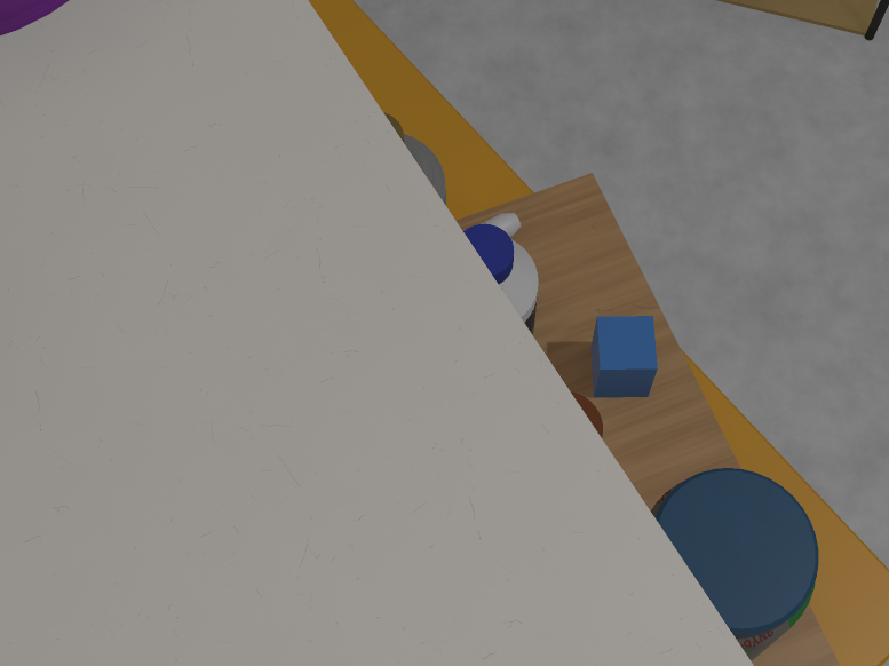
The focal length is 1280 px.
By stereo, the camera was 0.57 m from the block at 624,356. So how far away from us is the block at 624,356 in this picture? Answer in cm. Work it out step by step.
Distance = 57.0 cm, as given
No estimate is needed, so the answer is 57.0 cm.
